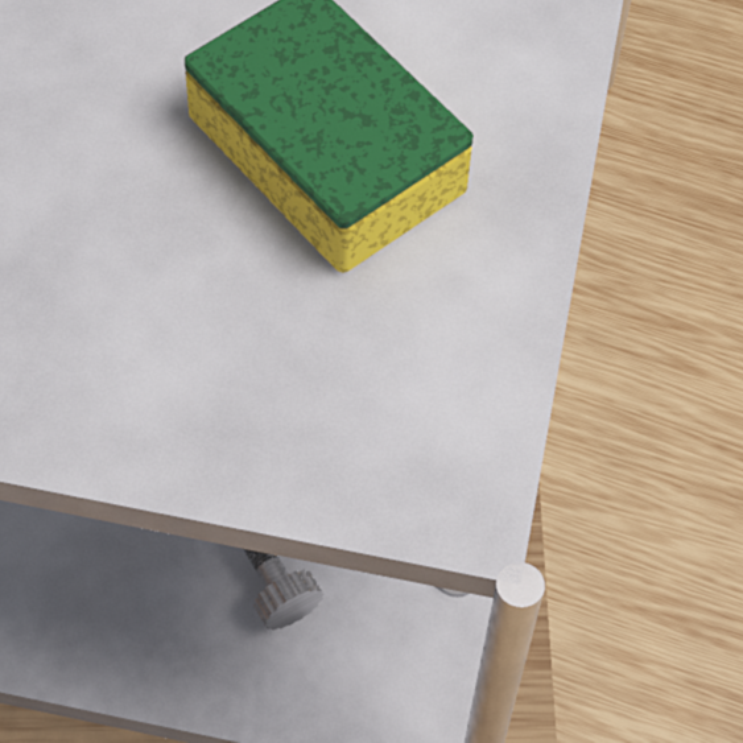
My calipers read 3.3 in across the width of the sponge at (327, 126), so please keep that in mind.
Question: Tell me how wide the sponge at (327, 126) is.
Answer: The stated value is 3.3 in.

